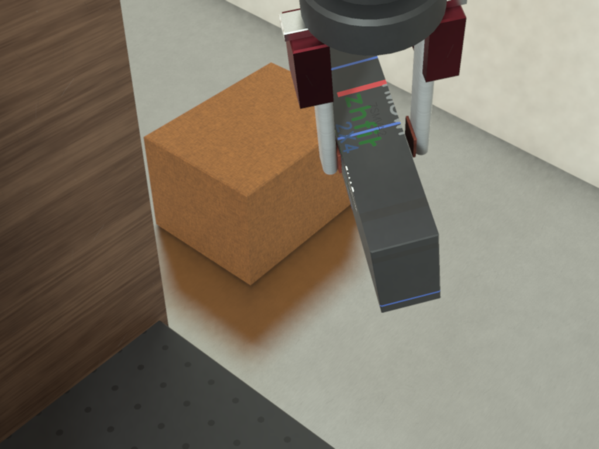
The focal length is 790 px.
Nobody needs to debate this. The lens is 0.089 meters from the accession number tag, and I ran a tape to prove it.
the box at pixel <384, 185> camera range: 0.48 meters.
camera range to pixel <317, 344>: 2.06 meters.
